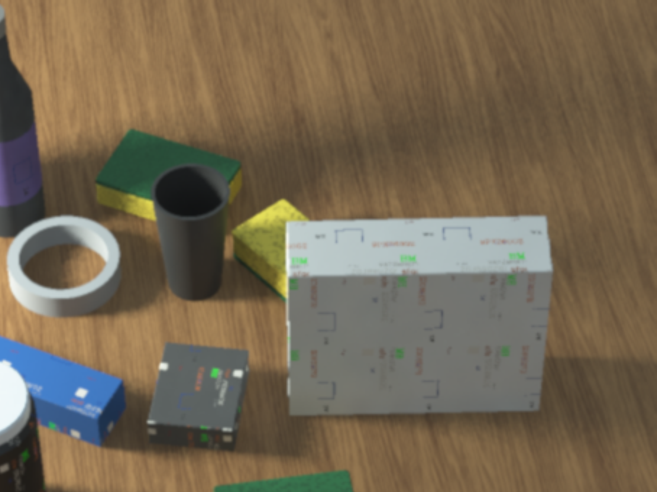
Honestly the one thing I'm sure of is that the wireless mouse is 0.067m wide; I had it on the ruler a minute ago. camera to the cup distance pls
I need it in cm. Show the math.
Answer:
Physical size ≈ 5.5 cm
Edges: (158, 232), (225, 232)
Size in pixels = 225 - 158 = 67 px
Focal length ≈ 2580 px
Distance from the camera = focal length × physical size / size in pixels = 2580 × 5.5 / 67 = 211.8 cm
